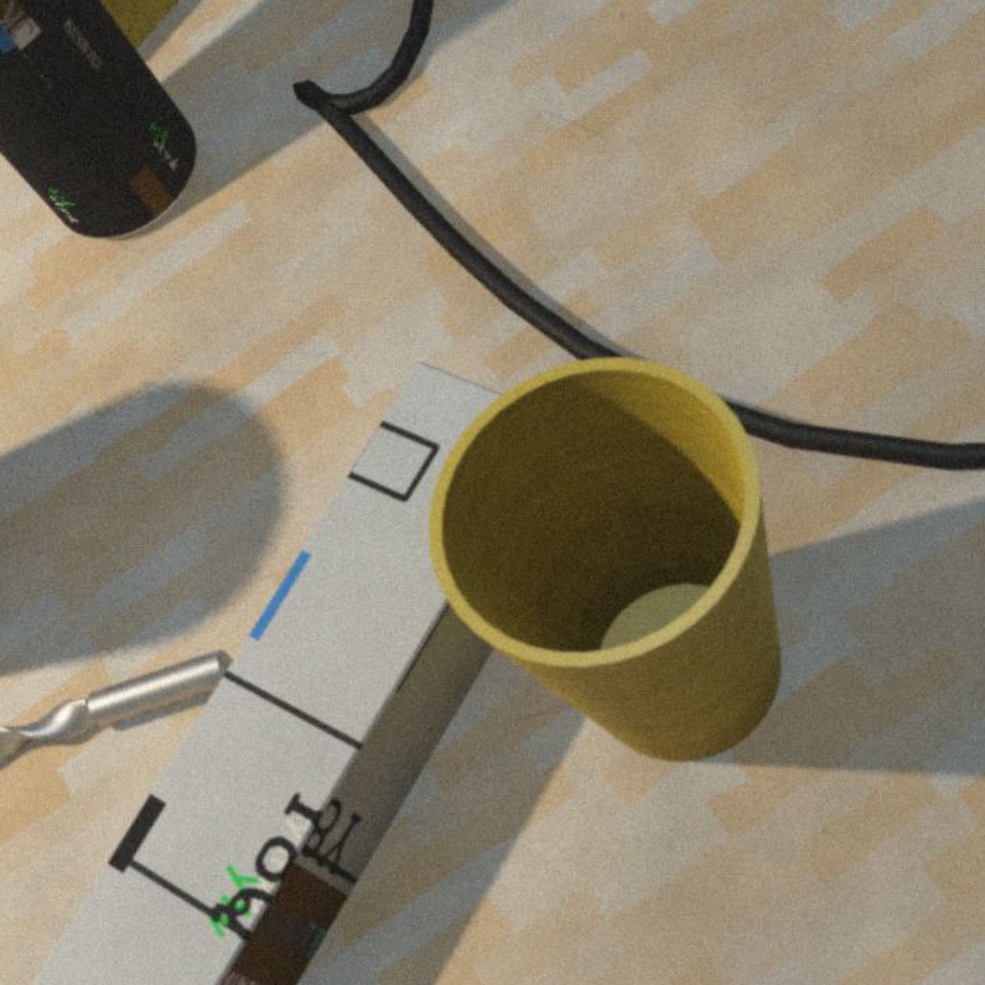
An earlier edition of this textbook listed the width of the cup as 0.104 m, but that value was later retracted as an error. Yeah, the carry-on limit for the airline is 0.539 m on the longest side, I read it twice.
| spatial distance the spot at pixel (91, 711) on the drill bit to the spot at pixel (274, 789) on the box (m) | 0.084 |
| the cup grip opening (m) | 0.068 |
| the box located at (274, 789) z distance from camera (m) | 0.428 |
